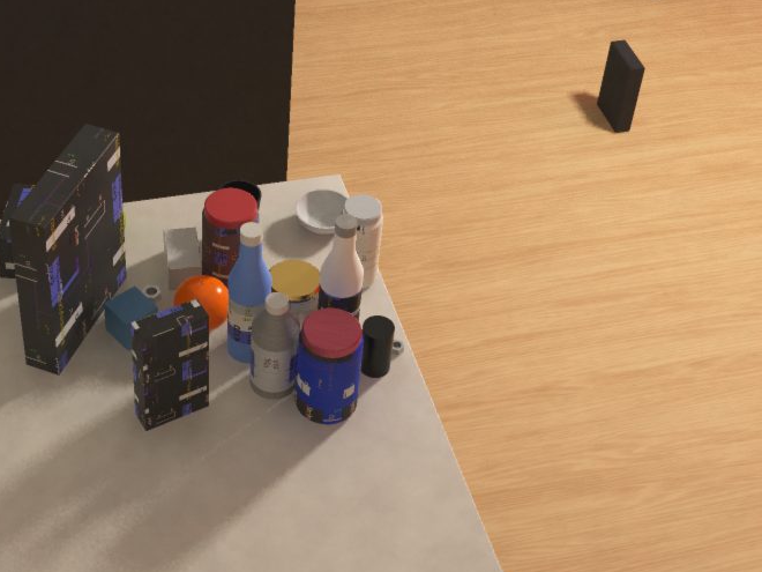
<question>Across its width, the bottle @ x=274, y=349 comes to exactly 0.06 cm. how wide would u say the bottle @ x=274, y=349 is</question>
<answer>It looks closer to 0.06 meters, so I'd double-check that 0.06 cm.</answer>
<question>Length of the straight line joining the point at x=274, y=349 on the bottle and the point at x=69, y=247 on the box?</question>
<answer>0.3 meters</answer>
